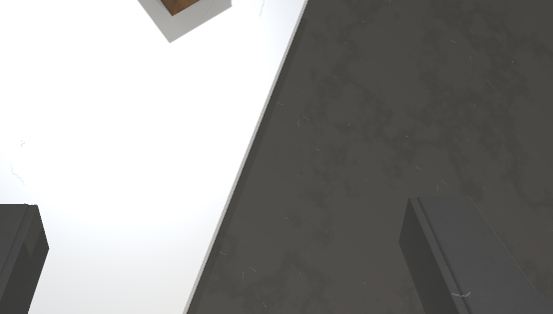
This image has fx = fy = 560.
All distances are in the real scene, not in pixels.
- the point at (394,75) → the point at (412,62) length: 4.9 cm
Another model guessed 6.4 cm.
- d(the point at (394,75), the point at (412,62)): 4.9 cm
